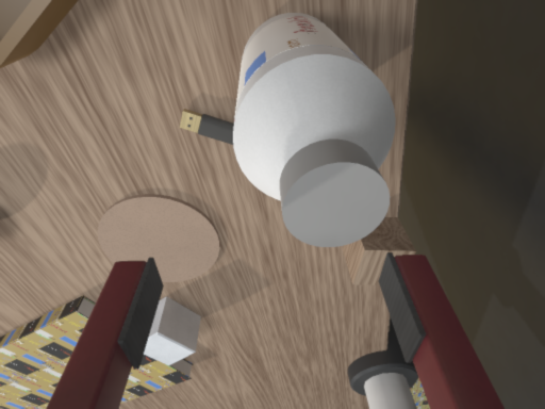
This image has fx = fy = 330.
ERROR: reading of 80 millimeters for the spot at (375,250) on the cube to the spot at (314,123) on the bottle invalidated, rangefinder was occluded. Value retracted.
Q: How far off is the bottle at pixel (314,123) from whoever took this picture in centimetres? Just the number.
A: 9.7
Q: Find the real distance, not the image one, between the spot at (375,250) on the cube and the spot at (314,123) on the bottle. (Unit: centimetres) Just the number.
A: 17
